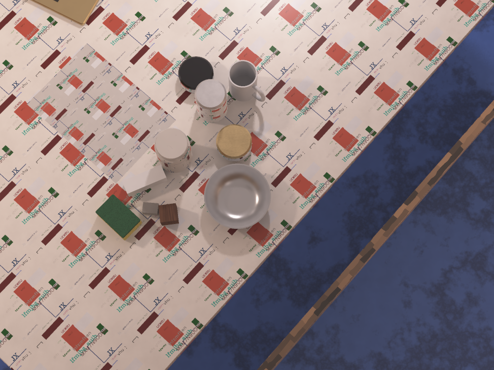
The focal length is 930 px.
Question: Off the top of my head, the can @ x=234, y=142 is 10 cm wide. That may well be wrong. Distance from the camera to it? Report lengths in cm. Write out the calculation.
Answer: True span ≈ 8.3 cm
Edges: (216, 142), (251, 142)
Span in the image = 251 - 216 = 35 px
Depth = focal length · true span / span in the image = 930 · 8.3 / 35 = 220.5 cm
